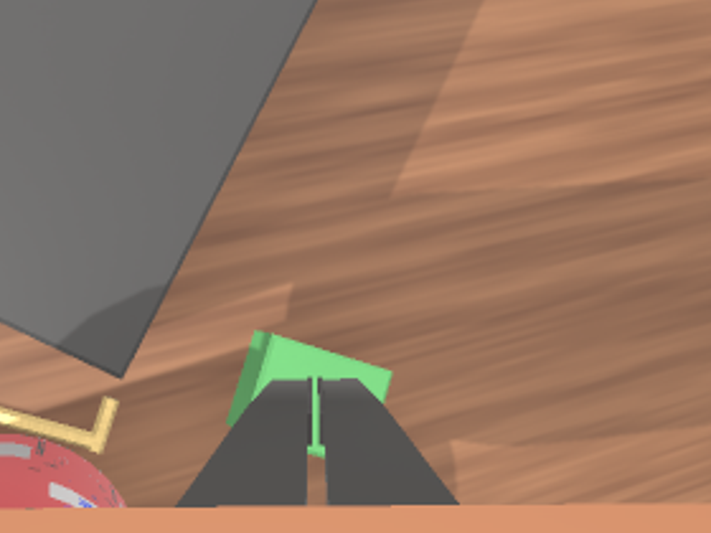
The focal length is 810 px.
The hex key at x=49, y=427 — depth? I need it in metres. 0.201 m
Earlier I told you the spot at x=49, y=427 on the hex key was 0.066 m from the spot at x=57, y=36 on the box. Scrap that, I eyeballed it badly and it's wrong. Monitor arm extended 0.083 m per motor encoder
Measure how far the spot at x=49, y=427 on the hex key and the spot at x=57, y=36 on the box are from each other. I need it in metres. 0.114 m
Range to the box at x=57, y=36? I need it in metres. 0.123 m
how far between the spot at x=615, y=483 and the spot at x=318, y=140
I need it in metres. 0.143 m
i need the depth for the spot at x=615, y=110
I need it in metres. 0.267 m
